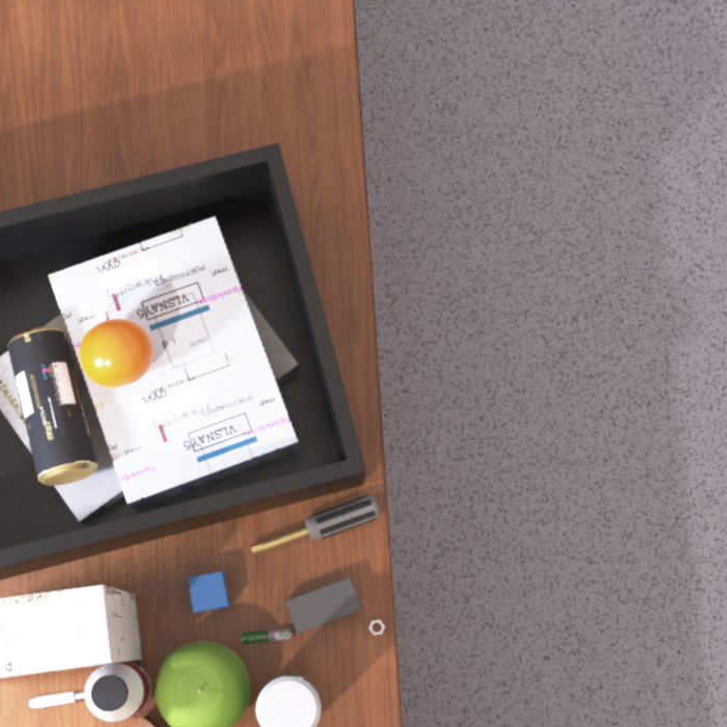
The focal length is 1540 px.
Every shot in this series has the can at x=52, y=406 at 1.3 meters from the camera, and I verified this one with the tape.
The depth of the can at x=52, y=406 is 1.3 meters.
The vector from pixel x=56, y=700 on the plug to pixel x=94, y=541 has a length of 0.18 meters.
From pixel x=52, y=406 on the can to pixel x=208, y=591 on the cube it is 0.21 meters.
